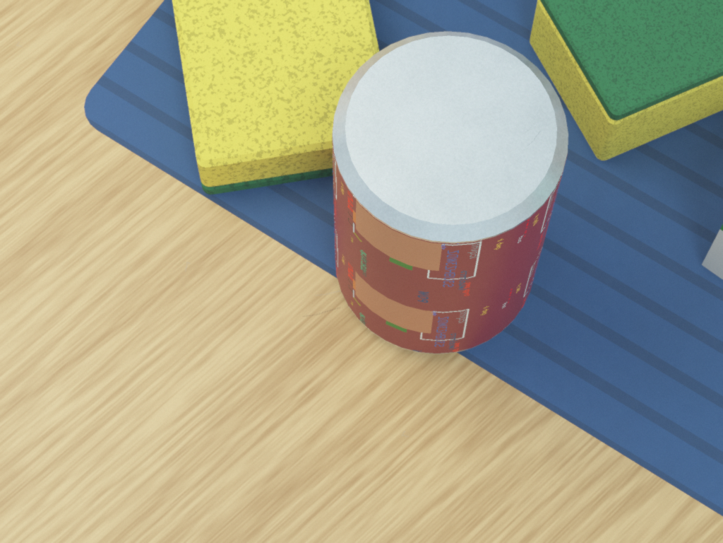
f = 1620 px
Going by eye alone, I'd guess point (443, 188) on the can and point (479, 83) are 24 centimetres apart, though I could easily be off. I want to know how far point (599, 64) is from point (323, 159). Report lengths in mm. Somewhere around 108 mm.
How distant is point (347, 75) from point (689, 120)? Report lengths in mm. Around 133 mm.
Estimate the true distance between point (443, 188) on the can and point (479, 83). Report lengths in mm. The distance is about 39 mm.
